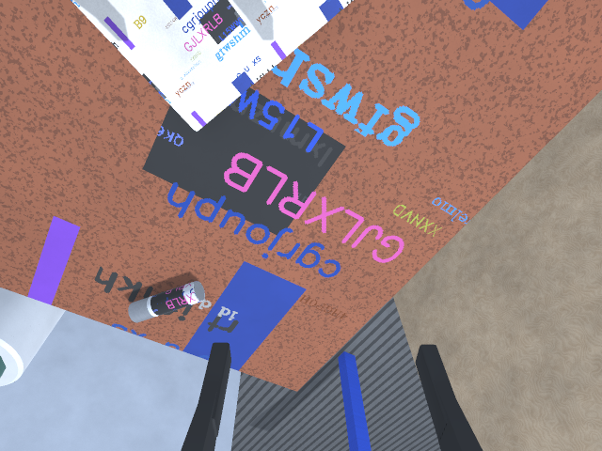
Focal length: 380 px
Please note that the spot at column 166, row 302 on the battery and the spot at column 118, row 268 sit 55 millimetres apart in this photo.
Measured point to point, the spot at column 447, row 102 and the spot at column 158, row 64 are 200 millimetres apart.
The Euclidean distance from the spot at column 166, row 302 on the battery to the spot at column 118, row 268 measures 55 millimetres.
